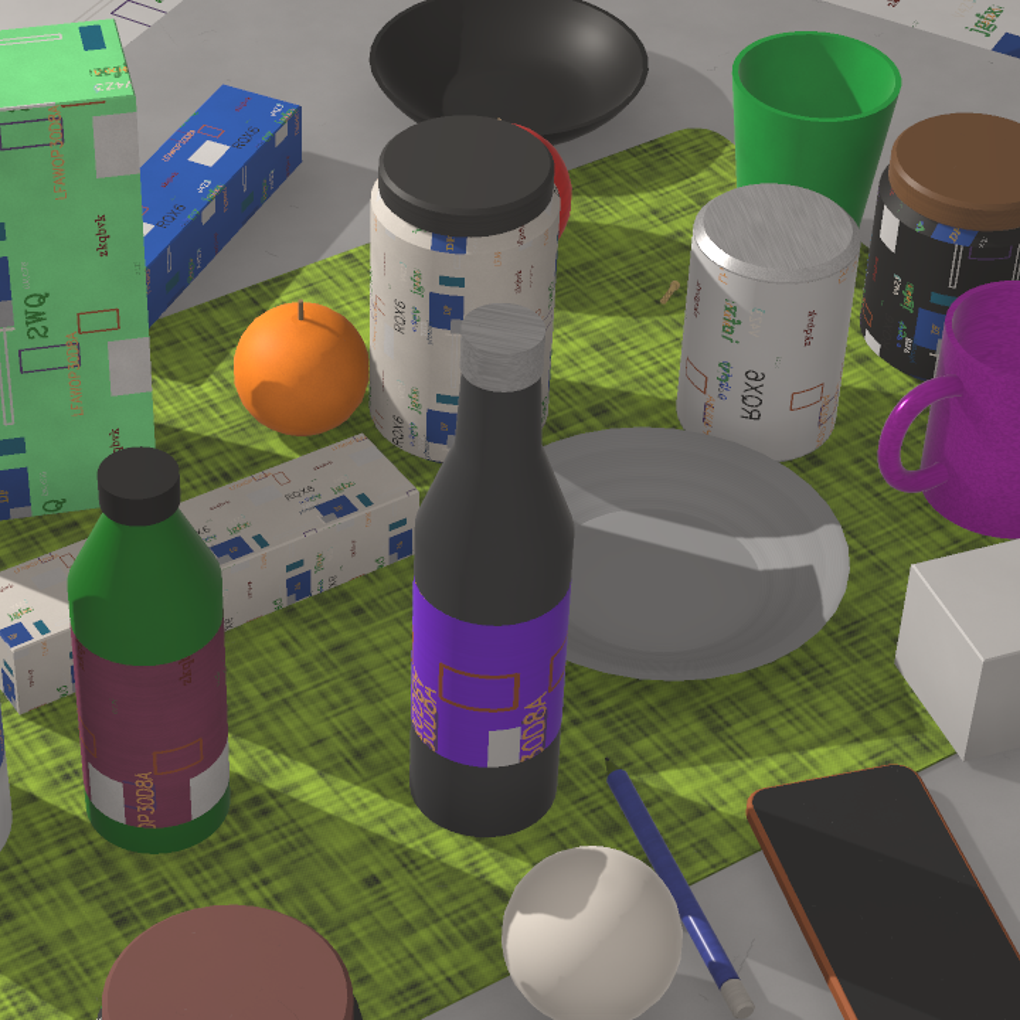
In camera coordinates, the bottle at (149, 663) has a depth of 1076mm.
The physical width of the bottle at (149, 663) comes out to 57mm.
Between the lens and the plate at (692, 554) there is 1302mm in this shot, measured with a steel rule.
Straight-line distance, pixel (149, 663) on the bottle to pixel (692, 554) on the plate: 308mm.
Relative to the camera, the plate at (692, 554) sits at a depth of 1302mm.
